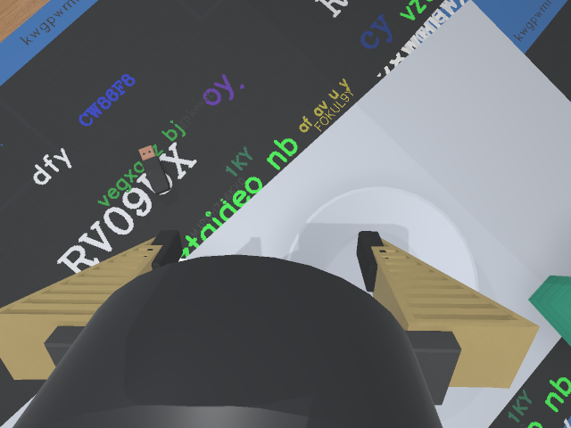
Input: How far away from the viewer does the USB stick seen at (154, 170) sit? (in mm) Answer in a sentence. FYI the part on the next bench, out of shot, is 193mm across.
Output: The USB stick seen at (154, 170) has a depth from the camera of 307mm.
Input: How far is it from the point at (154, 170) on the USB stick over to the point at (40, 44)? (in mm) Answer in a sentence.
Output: A straight line from the point at (154, 170) on the USB stick to the point at (40, 44) would be 168mm long.
